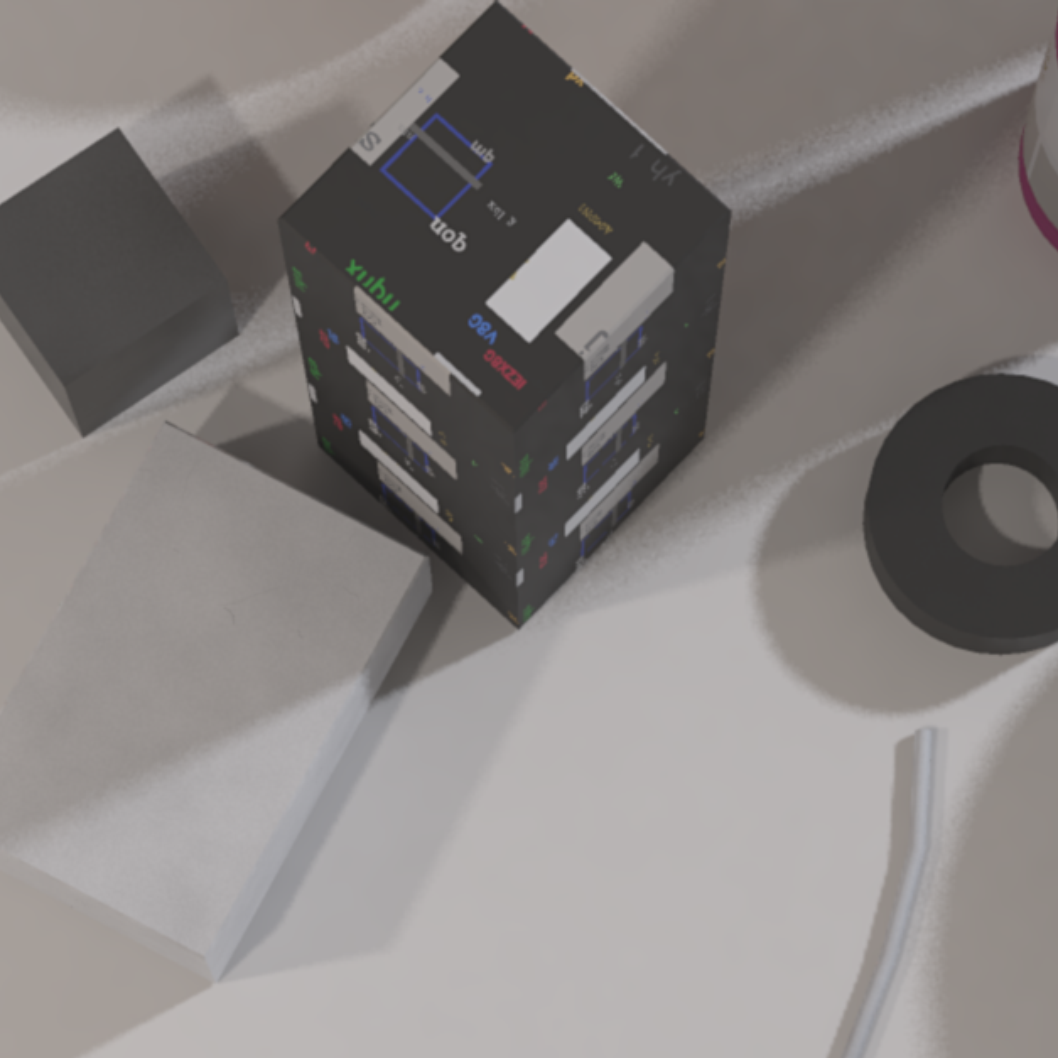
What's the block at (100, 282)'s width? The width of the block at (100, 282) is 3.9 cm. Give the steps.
Real size = 3.9 cm (your figure)
Answer: 3.9 cm
